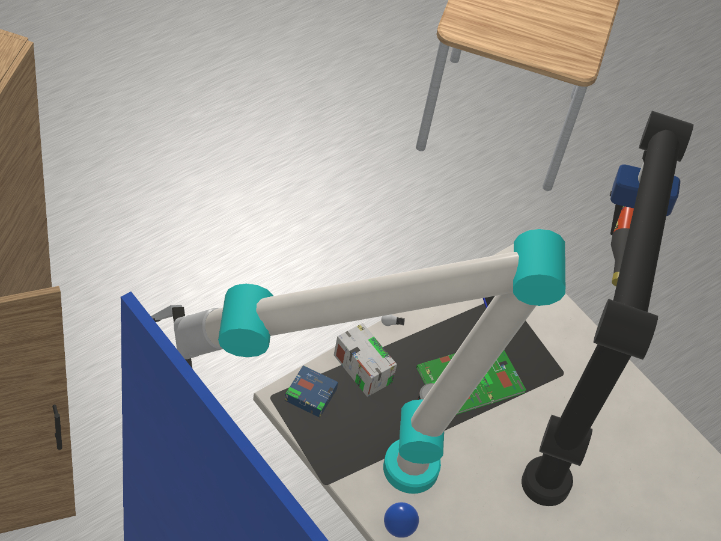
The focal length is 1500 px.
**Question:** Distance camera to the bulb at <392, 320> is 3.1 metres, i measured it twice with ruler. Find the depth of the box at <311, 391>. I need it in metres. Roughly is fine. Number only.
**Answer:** 3

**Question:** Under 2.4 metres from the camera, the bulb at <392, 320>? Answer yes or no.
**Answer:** no

